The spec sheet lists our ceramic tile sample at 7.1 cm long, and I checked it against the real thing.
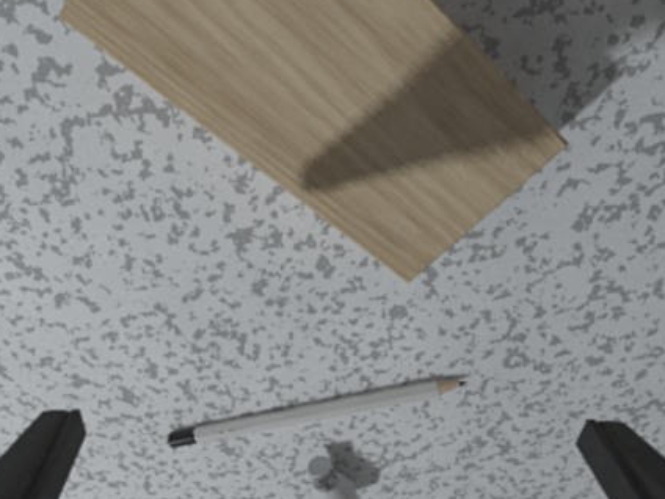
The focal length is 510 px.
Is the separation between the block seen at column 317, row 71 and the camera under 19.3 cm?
yes

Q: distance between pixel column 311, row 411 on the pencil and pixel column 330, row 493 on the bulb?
Going straight from pixel column 311, row 411 on the pencil to pixel column 330, row 493 on the bulb covers 4.4 cm.

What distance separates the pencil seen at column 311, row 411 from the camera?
The scene depth at the pencil seen at column 311, row 411 is 21.6 cm.

